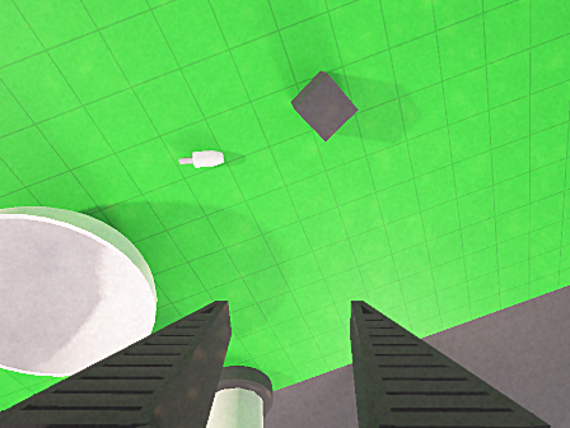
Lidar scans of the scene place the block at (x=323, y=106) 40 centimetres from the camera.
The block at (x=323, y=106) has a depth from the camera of 40 centimetres.
